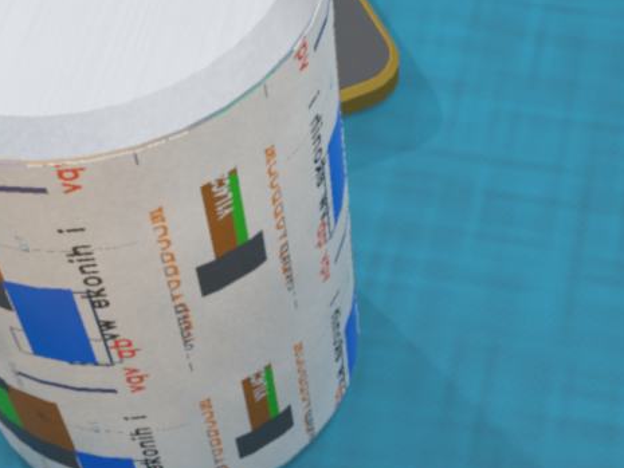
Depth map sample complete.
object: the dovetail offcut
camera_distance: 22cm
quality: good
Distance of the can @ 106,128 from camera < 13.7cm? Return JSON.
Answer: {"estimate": false}
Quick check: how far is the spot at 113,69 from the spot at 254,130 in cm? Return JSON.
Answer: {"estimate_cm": 2.1}
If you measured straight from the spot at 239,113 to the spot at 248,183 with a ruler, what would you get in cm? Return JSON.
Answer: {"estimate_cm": 1.5}
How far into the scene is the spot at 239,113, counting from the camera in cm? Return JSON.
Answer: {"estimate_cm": 20.5}
